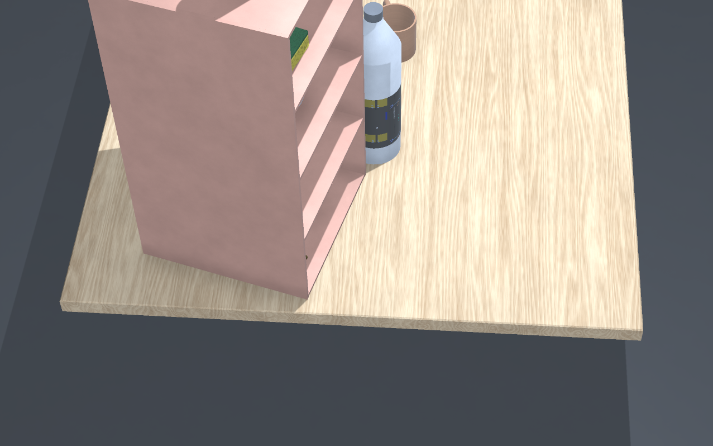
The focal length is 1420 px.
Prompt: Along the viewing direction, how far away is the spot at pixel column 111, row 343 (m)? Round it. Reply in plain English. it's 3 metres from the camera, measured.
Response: It's 3 metres away.

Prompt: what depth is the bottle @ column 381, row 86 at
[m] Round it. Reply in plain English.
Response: The depth is 2.3 metres.

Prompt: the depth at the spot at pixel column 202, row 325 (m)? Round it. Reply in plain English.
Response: Depth: 3 metres.

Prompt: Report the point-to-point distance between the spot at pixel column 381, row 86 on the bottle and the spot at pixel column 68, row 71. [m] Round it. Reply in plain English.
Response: It comes to 1.5 metres.

